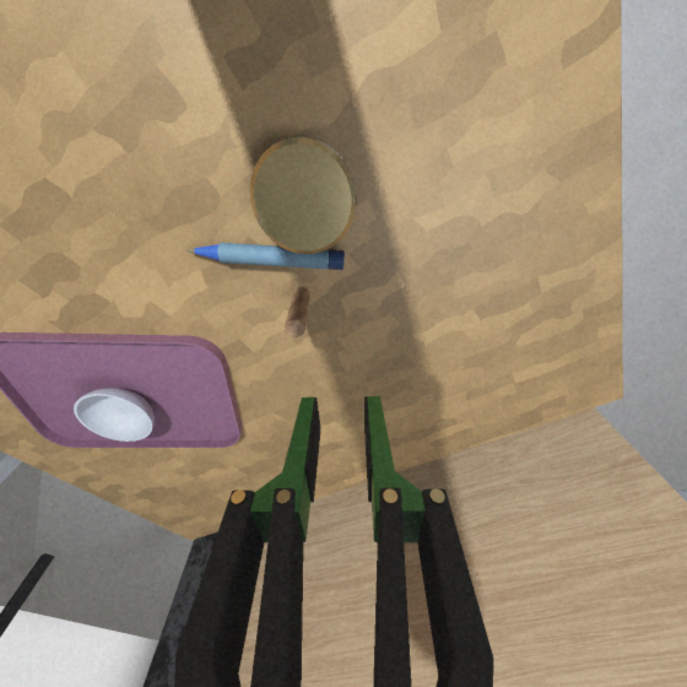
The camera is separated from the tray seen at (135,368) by 36 cm.
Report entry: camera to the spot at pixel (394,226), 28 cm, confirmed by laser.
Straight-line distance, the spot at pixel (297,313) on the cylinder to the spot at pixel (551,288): 28 cm.
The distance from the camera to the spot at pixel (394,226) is 28 cm.
